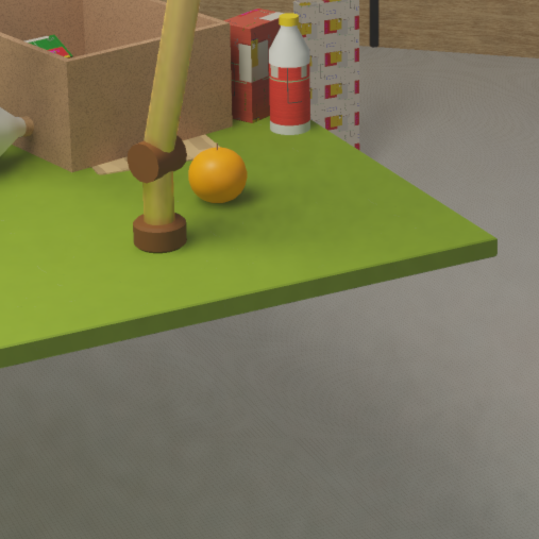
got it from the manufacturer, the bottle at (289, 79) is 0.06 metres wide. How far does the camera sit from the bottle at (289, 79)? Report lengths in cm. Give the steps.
Physical span = 6.0 cm (your figure)
Opposite edges: (269, 73), (309, 73)
Apparent span = 309 - 269 = 40 px
Focal length: about 1760 px
Depth = focal length * physical span / apparent span = 1760 * 6.0 / 40 = 264.0 cm
